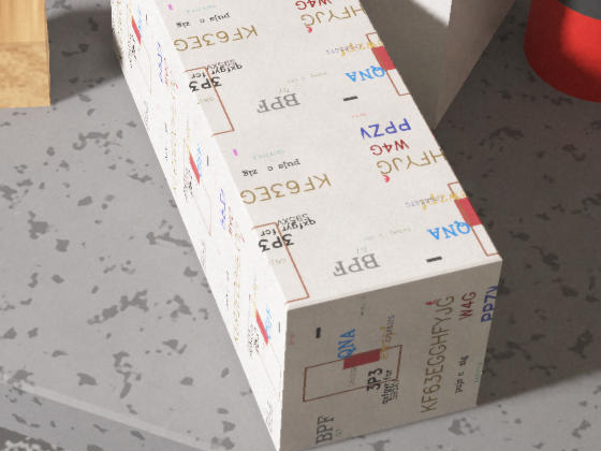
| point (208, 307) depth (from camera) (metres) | 0.628 |
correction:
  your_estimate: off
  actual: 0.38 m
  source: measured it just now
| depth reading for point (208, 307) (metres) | 0.38 |
